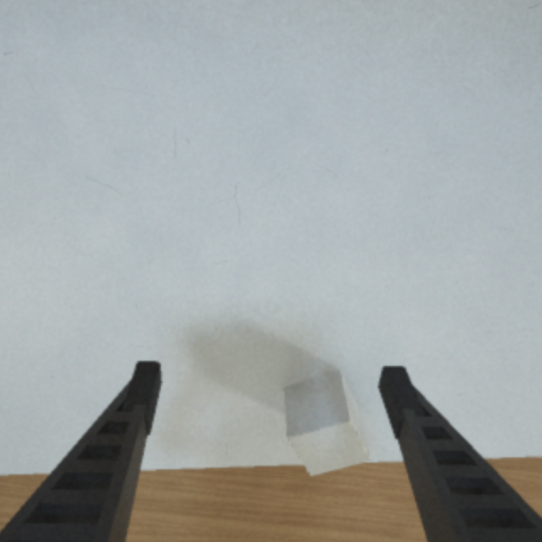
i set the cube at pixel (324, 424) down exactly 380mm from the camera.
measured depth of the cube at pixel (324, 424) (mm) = 380
